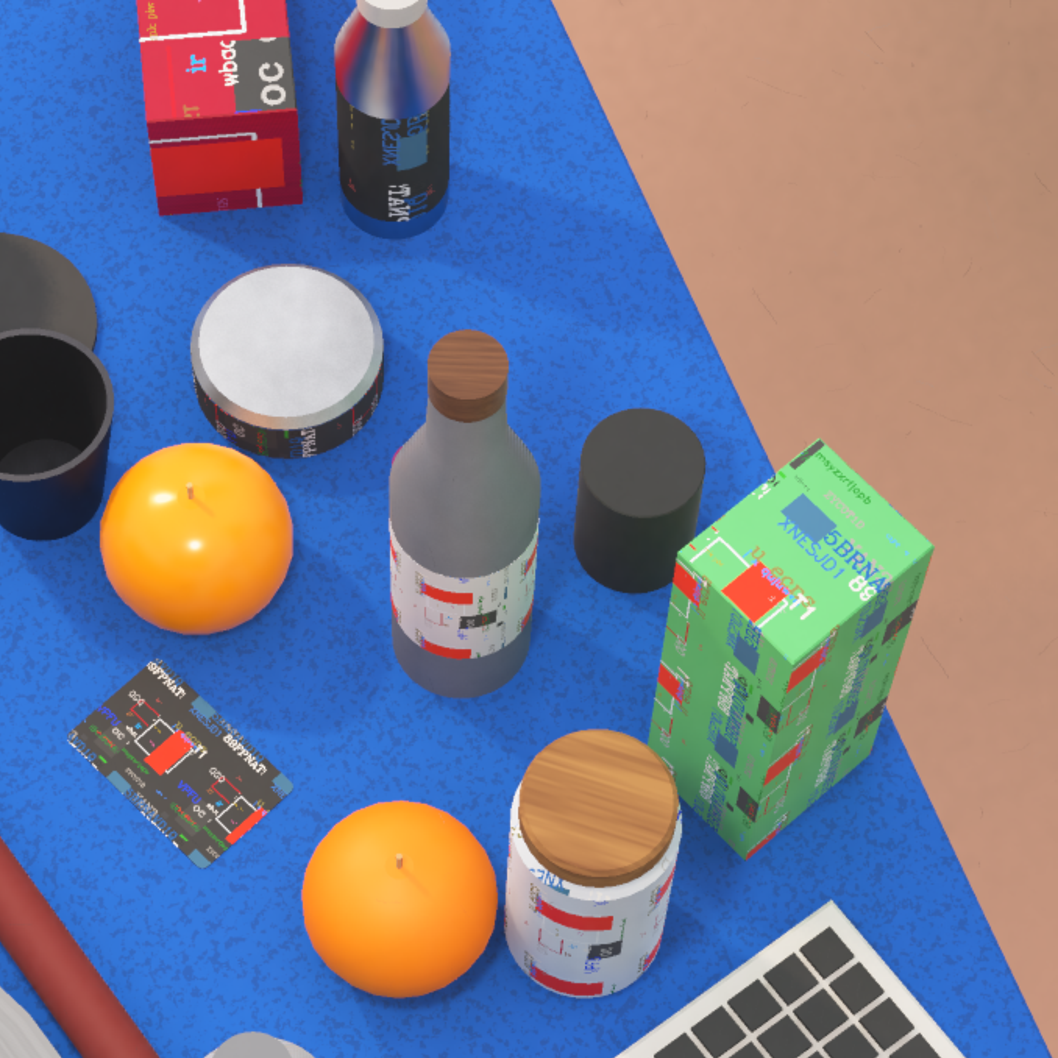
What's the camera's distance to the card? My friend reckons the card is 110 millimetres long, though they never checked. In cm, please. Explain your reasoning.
Actual size ~ 8.5 cm
Opposite edges: (112, 697), (249, 829)
Apparent size = sqrt((249 - 112)**2 + (829 - 697)**2) = 190 px
Focal length ~ 3210 px
Distance from the camera = focal length * actual size / apparent size = 3210 * 8.5 / 190 = 143.6 cm
